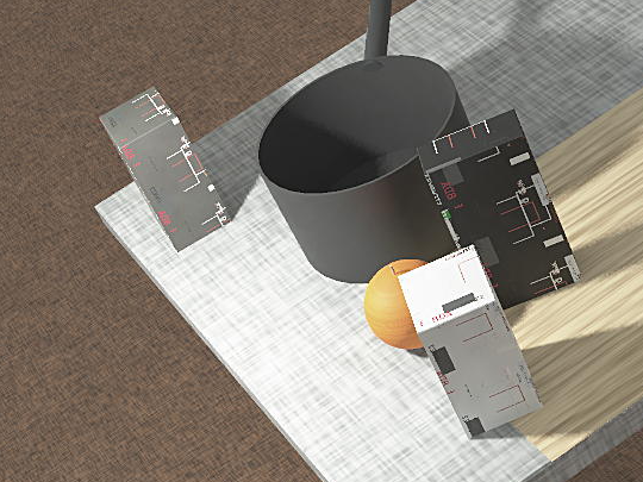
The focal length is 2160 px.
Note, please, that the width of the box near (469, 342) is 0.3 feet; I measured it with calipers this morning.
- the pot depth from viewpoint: 9.2 feet
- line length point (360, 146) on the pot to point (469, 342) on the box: 1.9 feet
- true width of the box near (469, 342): 0.3 feet
